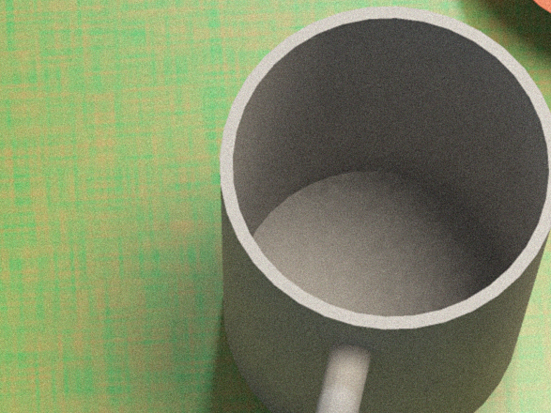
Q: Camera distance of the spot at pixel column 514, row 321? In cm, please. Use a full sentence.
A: The spot at pixel column 514, row 321 sits 76.1 cm from the camera.
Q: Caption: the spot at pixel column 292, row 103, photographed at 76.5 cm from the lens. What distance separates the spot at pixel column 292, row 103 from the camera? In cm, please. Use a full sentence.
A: The depth at the spot at pixel column 292, row 103 is 76.5 cm.
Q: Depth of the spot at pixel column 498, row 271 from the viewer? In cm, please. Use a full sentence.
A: The distance from the camera to the spot at pixel column 498, row 271 is 82.7 cm.
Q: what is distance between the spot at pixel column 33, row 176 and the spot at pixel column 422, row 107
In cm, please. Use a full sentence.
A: From the spot at pixel column 33, row 176 to the spot at pixel column 422, row 107 it is 11.8 cm.
